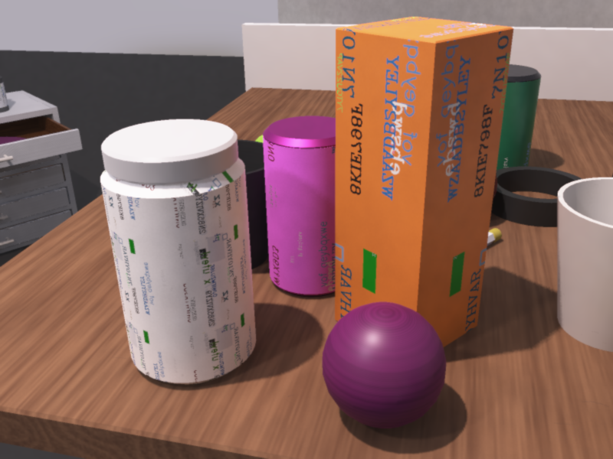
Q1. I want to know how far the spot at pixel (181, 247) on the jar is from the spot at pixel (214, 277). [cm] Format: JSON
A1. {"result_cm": 2.8}

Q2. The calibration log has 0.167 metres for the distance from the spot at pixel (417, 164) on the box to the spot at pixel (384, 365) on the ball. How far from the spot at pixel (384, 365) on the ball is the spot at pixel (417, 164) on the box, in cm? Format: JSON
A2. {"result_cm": 16.7}

